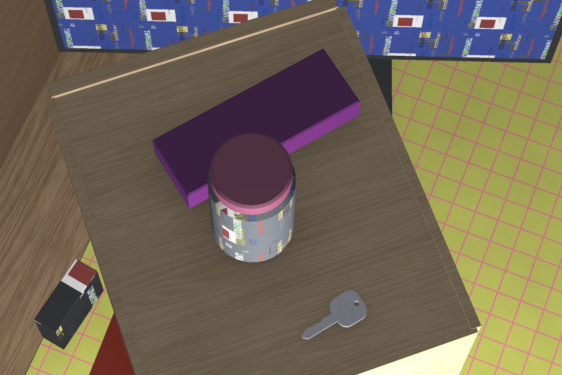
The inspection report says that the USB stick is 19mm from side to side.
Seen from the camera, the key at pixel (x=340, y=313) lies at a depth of 1105mm.
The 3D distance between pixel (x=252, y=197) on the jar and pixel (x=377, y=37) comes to 741mm.
